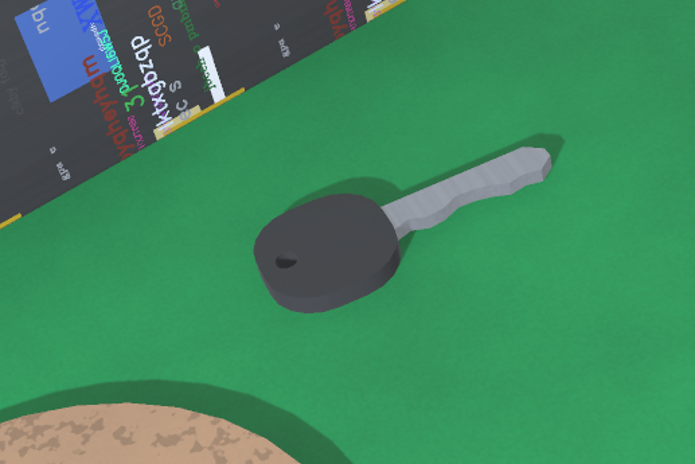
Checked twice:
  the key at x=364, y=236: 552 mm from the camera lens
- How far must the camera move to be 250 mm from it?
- 302 mm
